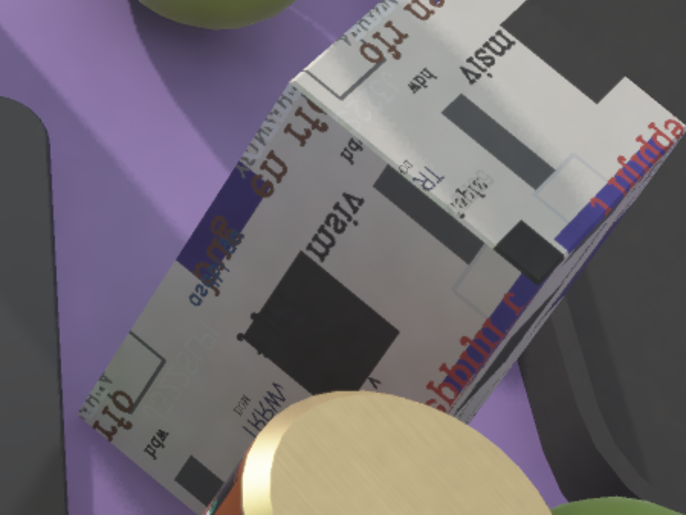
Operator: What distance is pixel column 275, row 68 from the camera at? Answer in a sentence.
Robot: The depth is 42.7 inches.
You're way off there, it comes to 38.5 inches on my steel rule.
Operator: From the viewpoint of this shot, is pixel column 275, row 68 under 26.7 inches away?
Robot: no
